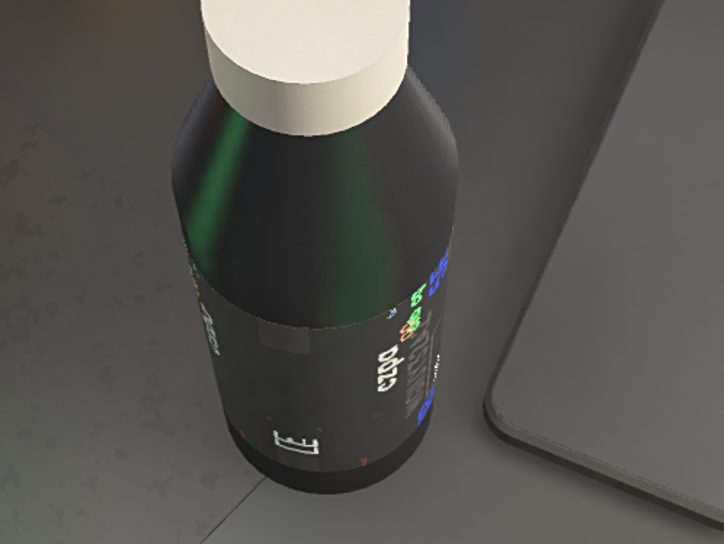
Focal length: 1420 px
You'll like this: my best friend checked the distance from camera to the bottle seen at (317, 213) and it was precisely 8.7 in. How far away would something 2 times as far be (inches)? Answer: 17.4
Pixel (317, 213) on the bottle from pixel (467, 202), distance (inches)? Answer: 5.5
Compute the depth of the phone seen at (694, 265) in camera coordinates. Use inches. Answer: 13.3
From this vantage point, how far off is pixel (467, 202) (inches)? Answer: 14
